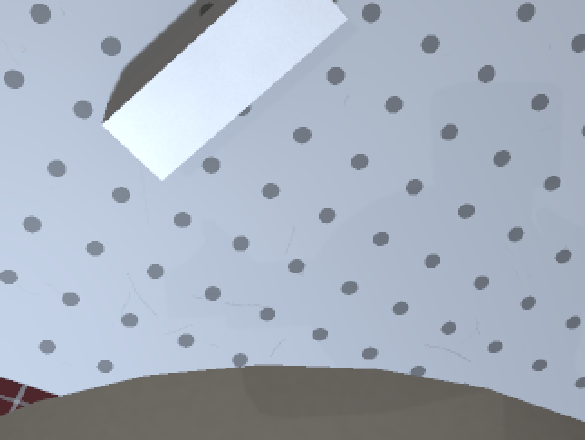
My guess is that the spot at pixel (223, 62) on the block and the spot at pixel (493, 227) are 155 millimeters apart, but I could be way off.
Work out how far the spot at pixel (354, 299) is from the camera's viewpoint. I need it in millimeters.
282 millimeters
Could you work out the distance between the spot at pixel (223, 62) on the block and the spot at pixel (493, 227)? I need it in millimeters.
120 millimeters
